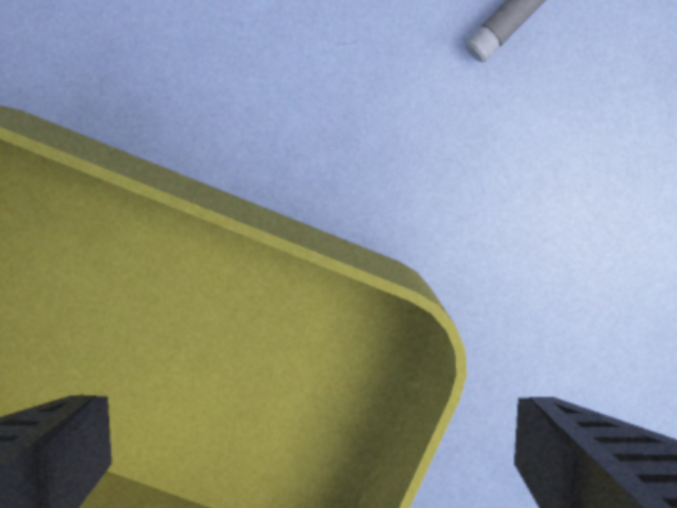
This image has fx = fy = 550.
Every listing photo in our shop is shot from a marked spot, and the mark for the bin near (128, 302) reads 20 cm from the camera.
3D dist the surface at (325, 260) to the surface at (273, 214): 4 cm
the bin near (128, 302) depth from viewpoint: 20 cm
